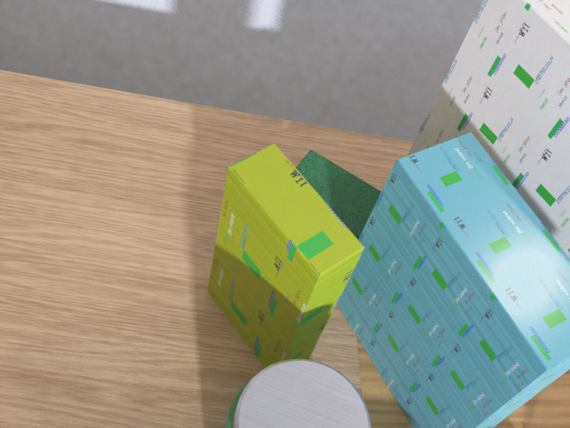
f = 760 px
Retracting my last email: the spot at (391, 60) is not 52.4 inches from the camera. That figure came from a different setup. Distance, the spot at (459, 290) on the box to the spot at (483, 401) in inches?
Roughly 3.1 inches.

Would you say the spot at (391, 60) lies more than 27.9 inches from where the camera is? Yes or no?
Yes.

